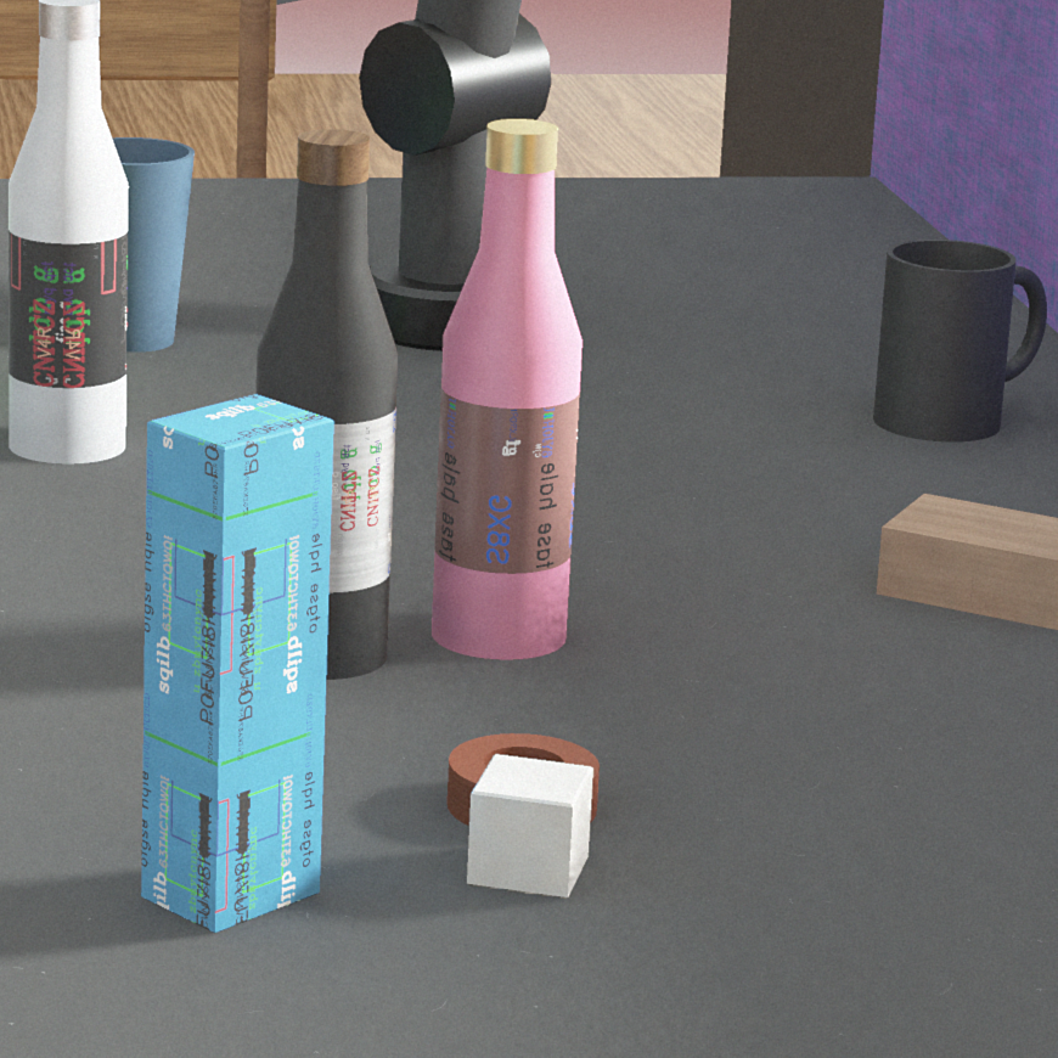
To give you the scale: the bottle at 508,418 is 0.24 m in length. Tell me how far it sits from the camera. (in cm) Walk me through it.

Actual size ≈ 24.0 cm (given)
Opposite edges: (496, 658), (523, 119)
Size in the image = √((523 - 496)² + (658 - 119)²) = 540 px
Focal length ≈ 3500 px
Distance from the camera = focal length · actual size / size in the image = 3500 · 24.0 / 540 = 155.6 cm
